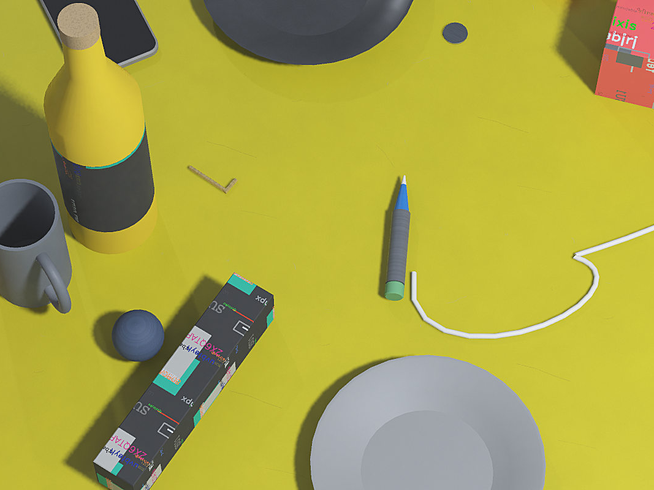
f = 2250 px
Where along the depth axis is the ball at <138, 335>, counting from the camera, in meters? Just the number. 1.81
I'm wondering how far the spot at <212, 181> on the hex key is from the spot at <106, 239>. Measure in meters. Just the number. 0.11
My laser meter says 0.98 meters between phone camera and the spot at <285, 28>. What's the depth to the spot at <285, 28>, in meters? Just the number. 0.98
